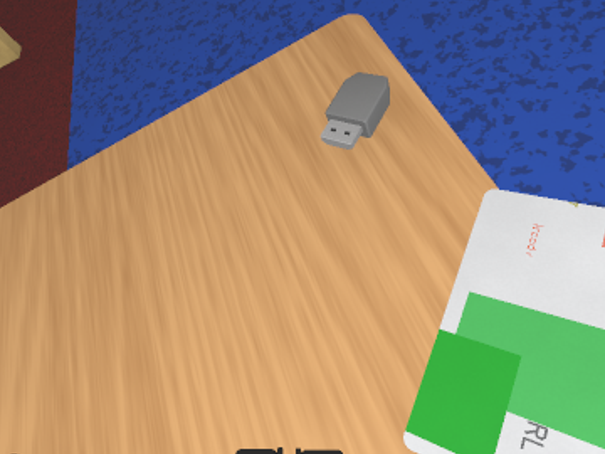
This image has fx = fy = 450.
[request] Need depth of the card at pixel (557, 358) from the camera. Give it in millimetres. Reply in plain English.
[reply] In camera coordinates, the card at pixel (557, 358) has a depth of 121 mm.
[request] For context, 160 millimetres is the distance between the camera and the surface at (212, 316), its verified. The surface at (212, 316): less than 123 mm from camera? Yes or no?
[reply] No.
